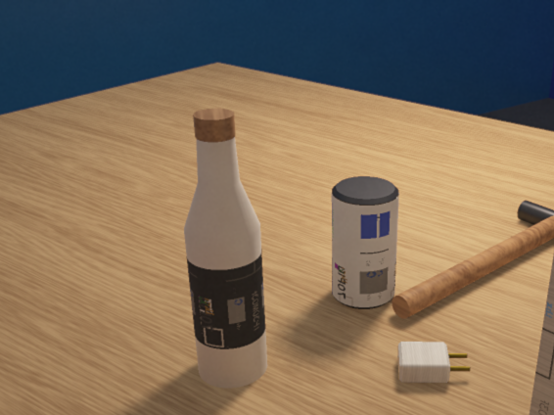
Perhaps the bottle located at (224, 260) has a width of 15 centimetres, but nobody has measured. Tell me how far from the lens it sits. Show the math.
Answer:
Physical span ≈ 5.7 cm
Edges: (186, 250), (260, 245)
Span in the image = sqrt((260 - 186)^2 + (250 - 245)^2) = 74 px
Focal length ≈ 720 px
Distance from the camera = focal length * physical span / span in the image = 720 * 5.7 / 74 = 55.5 cm
